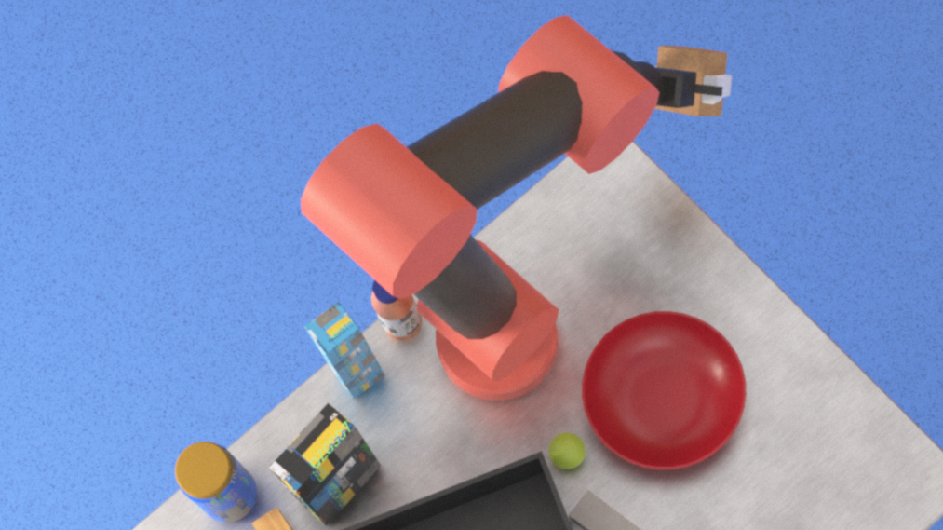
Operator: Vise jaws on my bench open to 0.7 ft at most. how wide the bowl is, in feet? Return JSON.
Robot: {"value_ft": 0.6}
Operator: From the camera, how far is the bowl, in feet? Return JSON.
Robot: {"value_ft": 7.2}
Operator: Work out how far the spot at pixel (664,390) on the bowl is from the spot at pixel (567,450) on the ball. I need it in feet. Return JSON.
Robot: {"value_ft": 0.4}
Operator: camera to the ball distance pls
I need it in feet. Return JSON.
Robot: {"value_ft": 7.1}
